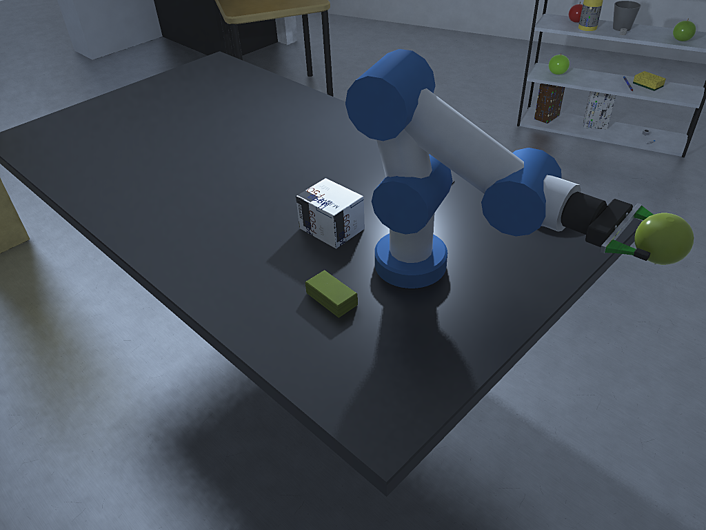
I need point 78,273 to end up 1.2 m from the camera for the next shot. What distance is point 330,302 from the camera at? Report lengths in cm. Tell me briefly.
About 89.4 cm.
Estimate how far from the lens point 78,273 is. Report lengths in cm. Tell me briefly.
Approximately 194.5 cm.
